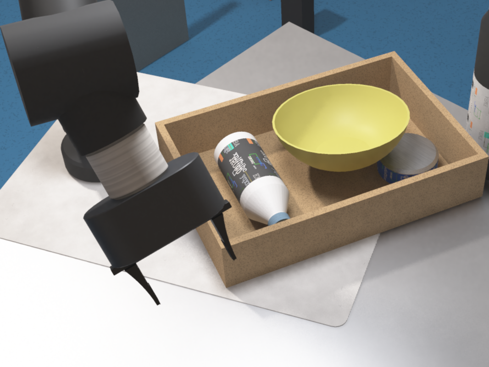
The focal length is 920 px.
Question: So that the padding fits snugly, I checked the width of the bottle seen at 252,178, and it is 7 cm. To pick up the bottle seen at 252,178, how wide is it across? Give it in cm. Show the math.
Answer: Physical size ≈ 7.0 cm (given)
No estimate is needed, so the answer is 7.0 cm.
